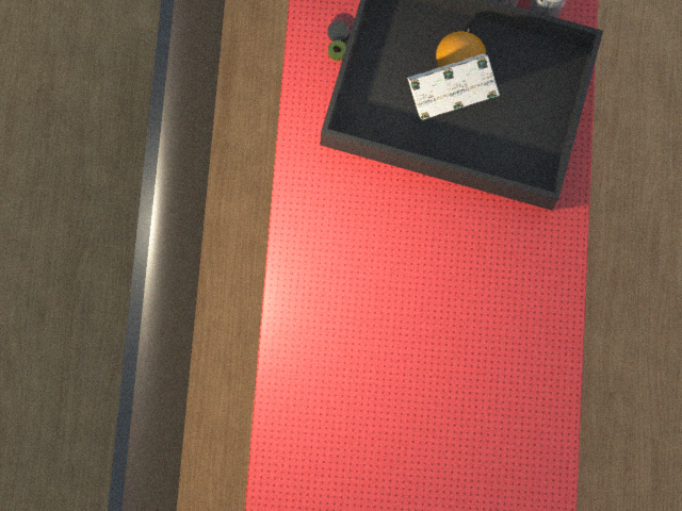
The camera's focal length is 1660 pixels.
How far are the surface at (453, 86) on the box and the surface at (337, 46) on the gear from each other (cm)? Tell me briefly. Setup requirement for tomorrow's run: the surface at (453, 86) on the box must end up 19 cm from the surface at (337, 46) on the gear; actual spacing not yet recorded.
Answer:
Just about 24 cm.
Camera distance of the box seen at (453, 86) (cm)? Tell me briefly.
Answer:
268 cm.
